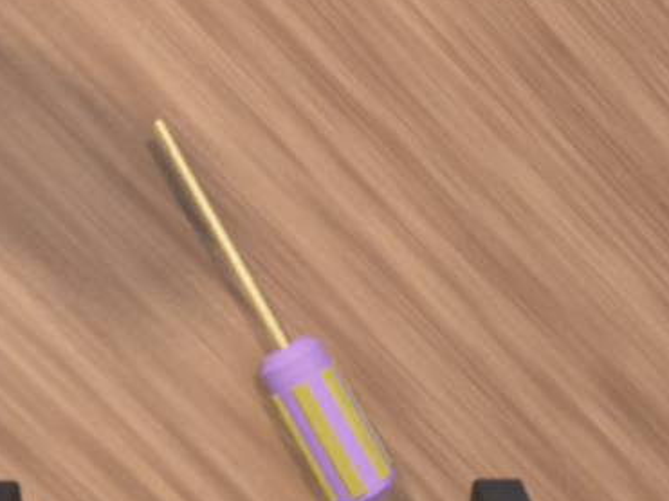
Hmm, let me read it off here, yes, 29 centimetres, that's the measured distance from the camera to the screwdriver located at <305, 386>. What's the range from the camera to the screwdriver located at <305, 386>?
You said it's 29 centimetres.
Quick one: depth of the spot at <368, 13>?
The camera is 37.5 centimetres from the spot at <368, 13>.
